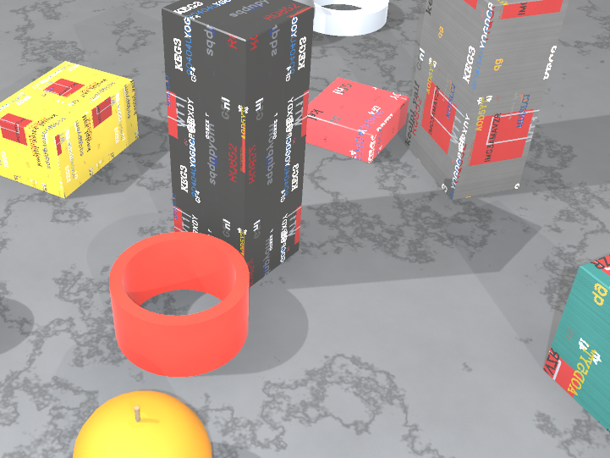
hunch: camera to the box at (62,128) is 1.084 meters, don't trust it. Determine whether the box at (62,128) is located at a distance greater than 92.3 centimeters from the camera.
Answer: no
